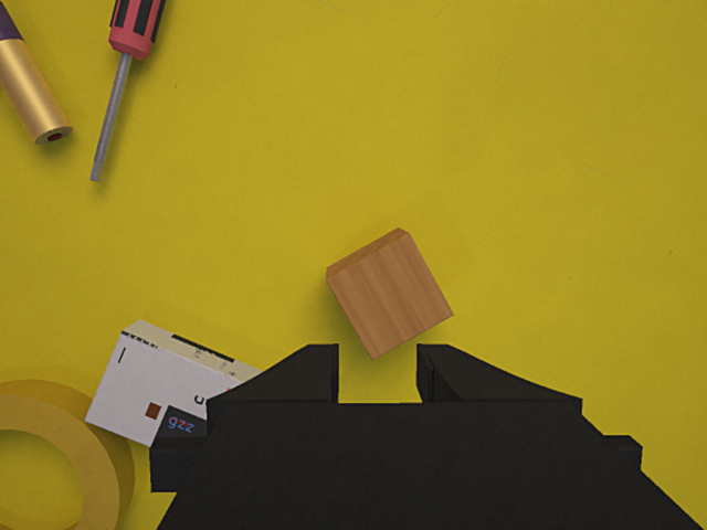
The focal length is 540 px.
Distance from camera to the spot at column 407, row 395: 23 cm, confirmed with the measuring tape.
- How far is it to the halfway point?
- 11.5 cm
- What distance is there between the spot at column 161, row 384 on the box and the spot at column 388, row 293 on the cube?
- 9.2 cm
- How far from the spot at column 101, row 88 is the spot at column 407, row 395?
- 17.3 cm
